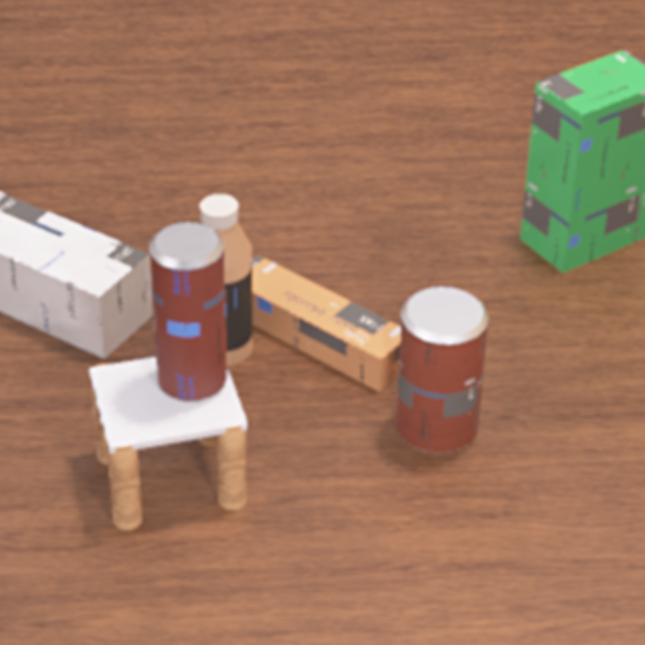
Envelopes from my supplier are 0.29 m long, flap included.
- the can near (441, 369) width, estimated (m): 0.06
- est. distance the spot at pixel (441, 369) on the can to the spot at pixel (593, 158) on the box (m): 0.29
